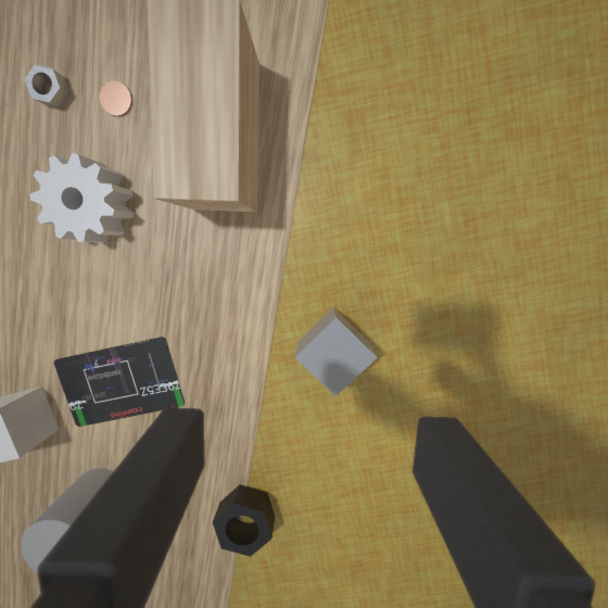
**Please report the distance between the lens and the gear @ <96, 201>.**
0.21 m

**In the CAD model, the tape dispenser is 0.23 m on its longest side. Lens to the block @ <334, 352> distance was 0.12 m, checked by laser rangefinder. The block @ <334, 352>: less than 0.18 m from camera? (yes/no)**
yes

